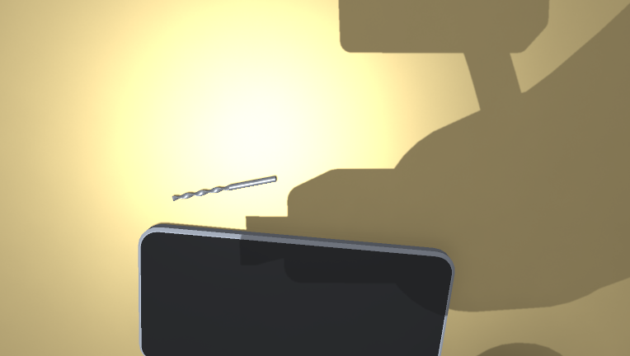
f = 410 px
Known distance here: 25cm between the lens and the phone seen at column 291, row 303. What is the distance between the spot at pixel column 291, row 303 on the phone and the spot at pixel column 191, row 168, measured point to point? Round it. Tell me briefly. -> It comes to 10cm.
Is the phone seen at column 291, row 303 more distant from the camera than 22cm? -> yes
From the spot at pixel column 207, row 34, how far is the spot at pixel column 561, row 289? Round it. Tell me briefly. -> 26cm
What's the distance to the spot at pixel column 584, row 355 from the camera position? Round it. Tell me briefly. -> 26cm from the camera.
